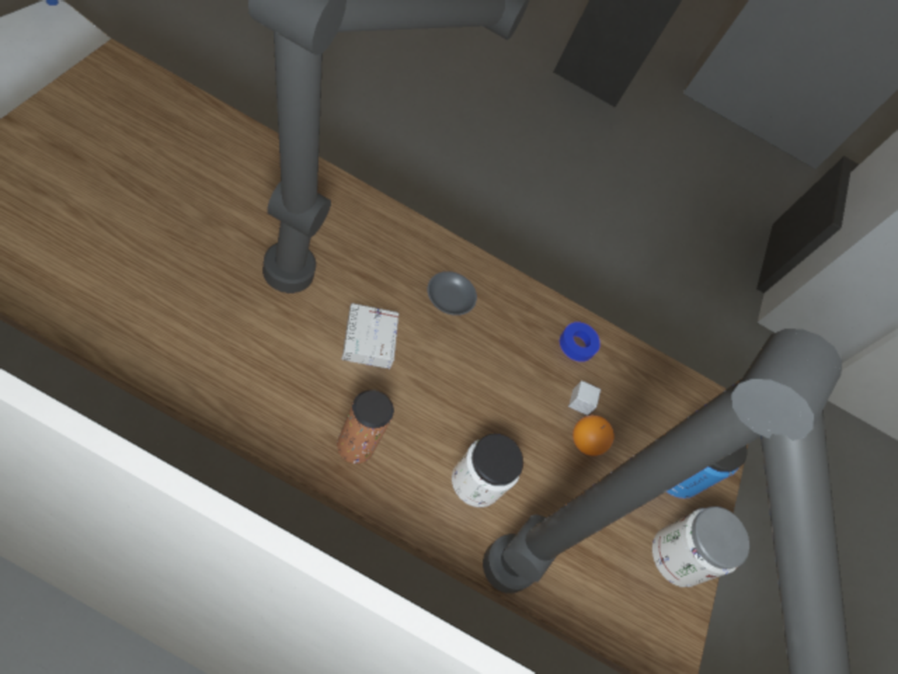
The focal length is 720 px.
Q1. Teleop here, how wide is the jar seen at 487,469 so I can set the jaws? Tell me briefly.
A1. Something like 71 mm.

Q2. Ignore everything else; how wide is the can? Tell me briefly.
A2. I'd say 47 mm.

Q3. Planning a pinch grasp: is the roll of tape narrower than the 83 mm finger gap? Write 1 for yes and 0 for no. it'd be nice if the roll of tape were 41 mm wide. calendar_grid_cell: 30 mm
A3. 1.

